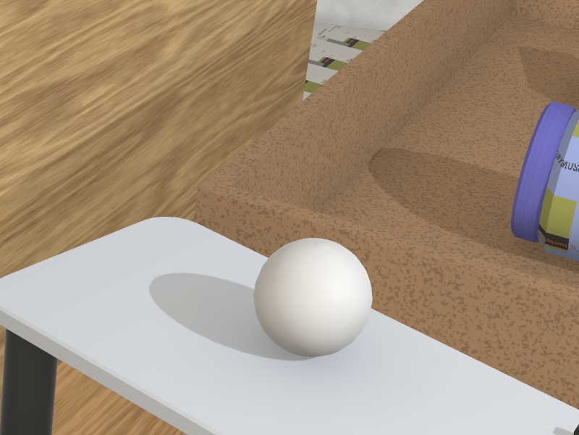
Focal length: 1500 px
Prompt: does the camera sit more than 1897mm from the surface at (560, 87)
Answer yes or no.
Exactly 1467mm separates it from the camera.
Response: no

